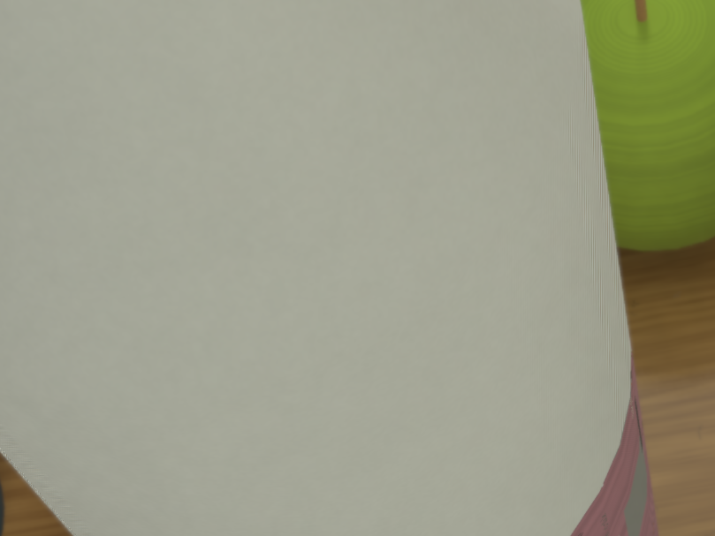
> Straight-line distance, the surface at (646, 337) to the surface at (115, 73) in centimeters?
About 29 cm.
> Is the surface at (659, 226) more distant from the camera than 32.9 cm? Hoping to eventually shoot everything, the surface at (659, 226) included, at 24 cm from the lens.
Yes.
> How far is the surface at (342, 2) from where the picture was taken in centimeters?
About 15.9 cm.
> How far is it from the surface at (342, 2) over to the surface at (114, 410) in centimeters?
About 4.7 cm.
